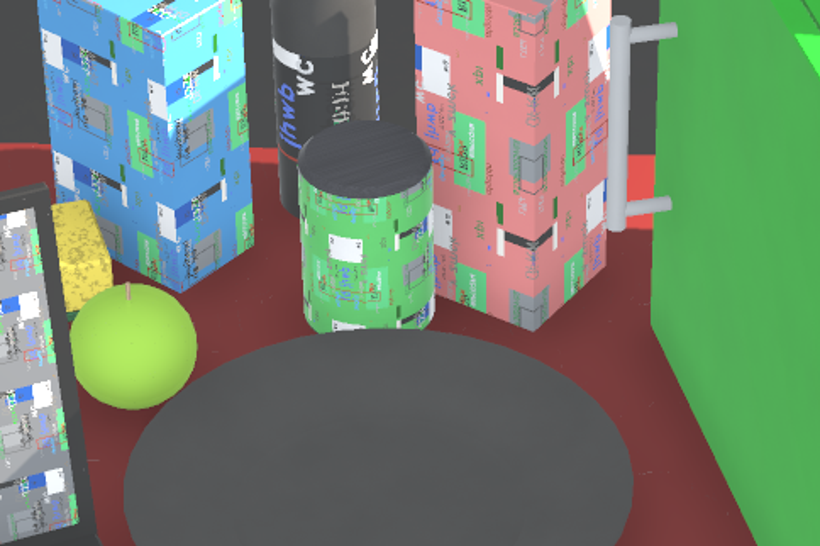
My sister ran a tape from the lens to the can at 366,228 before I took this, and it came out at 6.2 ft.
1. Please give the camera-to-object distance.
6.2 ft
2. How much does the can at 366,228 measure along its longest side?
Approx. 0.4 ft
